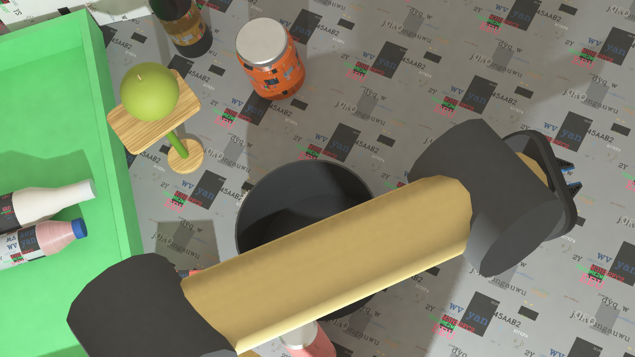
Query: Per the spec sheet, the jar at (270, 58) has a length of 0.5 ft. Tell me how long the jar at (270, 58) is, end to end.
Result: 0.5 ft.
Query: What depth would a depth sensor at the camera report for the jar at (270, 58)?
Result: It's 7 ft away.
